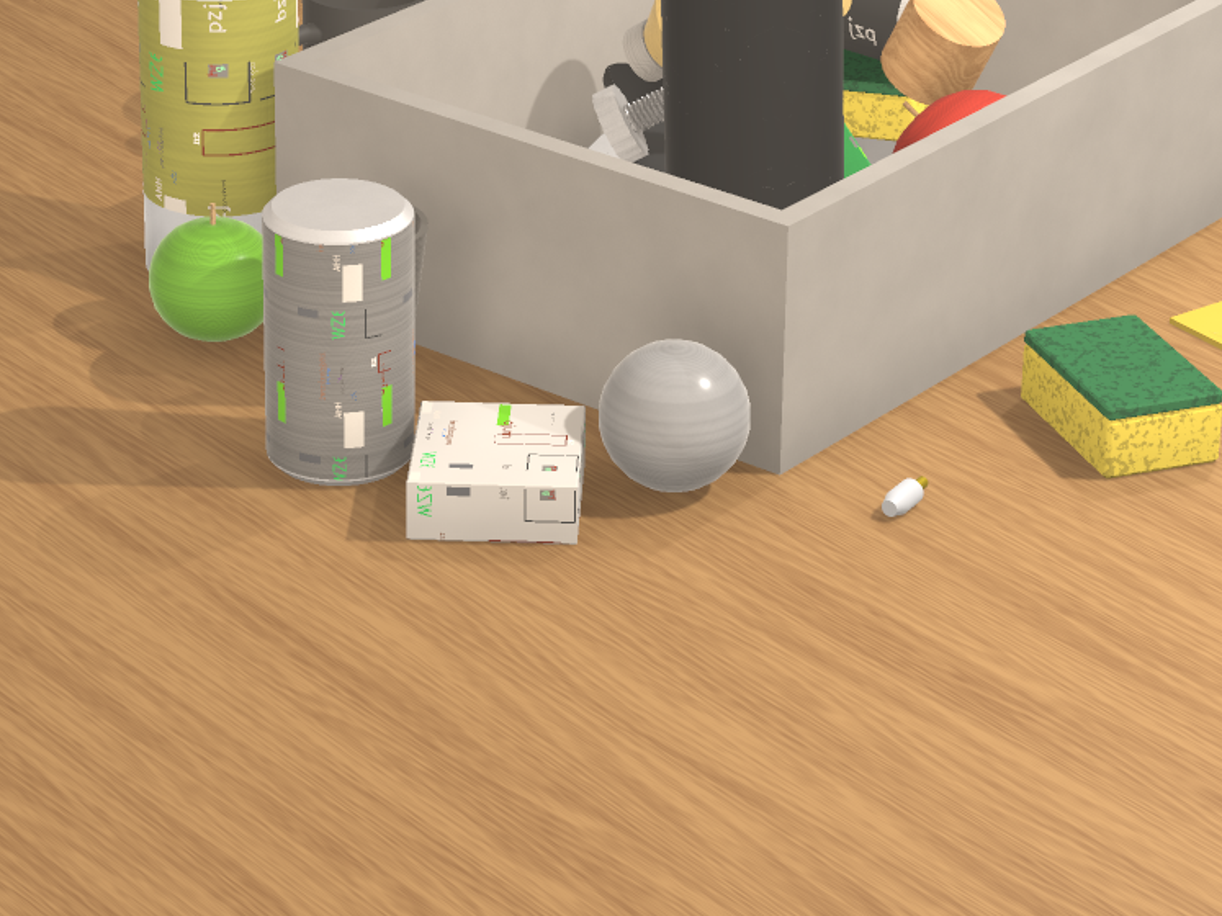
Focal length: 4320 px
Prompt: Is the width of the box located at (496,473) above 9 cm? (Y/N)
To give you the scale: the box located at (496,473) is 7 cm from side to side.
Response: N

